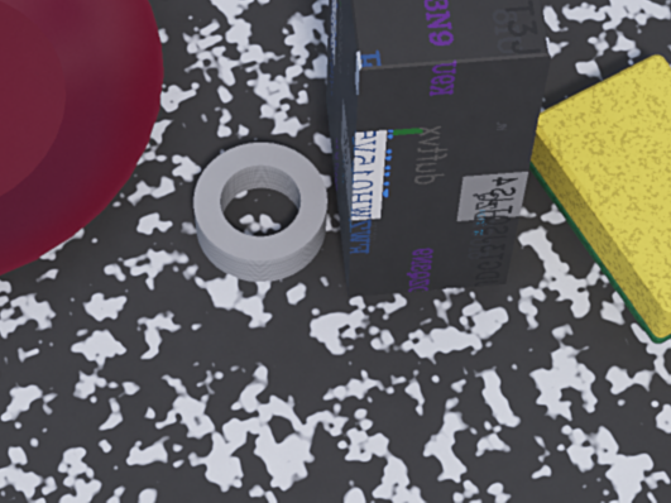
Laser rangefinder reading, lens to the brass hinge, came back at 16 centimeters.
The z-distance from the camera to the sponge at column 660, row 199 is 81 centimeters.
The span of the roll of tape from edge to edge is 5 centimeters.
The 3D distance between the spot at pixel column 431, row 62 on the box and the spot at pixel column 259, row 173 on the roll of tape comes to 18 centimeters.
